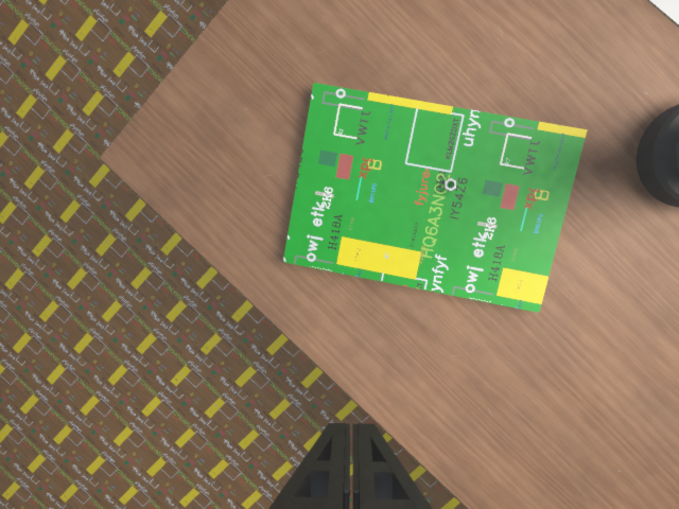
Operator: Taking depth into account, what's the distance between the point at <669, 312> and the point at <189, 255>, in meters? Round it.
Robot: 1.2 m.
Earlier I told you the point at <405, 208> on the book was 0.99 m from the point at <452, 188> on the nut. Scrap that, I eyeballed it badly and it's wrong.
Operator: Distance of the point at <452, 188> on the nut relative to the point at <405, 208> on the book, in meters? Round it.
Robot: 0.04 m.
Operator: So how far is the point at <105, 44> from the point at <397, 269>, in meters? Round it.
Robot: 1.33 m.
